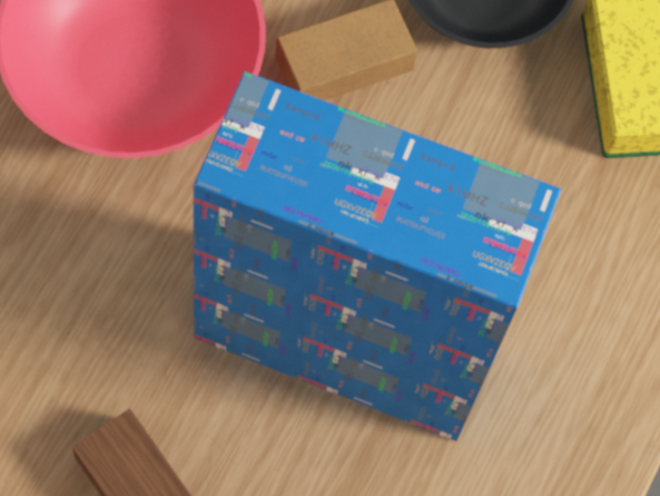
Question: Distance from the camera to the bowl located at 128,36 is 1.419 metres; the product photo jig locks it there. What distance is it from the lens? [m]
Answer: 1.419 metres

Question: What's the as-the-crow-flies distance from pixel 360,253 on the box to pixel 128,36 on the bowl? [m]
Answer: Around 0.396 metres

